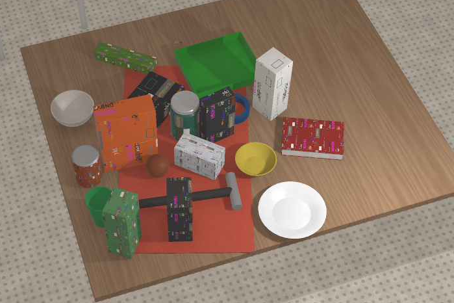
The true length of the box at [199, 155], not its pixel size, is 0.5 ft.
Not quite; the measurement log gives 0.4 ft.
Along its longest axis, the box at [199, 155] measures 0.4 ft.
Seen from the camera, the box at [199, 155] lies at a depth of 6.5 ft.
